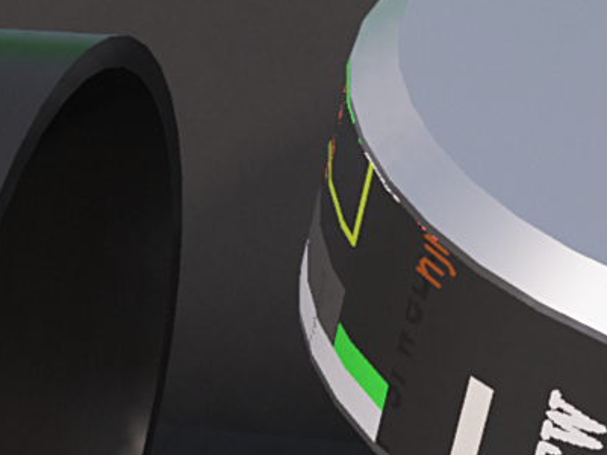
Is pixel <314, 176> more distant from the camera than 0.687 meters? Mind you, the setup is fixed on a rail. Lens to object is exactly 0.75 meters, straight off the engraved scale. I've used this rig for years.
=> Yes
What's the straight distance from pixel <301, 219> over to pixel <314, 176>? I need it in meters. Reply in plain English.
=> I get 0.009 meters.
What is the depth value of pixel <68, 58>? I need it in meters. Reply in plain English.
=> The camera is 0.563 meters from pixel <68, 58>.
